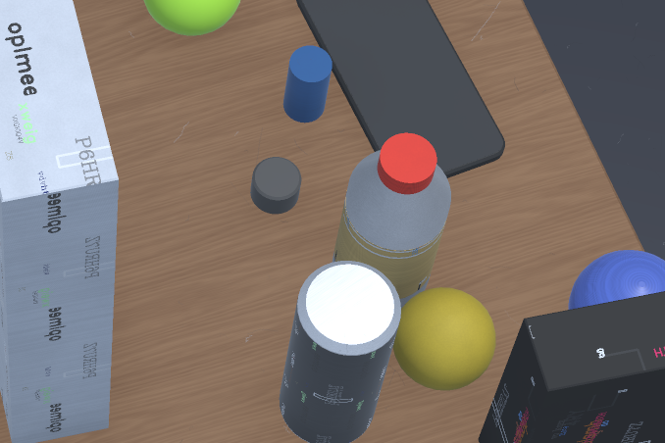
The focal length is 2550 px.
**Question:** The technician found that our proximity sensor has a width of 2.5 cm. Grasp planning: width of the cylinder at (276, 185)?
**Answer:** 2.8 cm.

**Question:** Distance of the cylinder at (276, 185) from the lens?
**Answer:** 146.4 cm.

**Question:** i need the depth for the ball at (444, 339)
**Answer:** 137.9 cm.

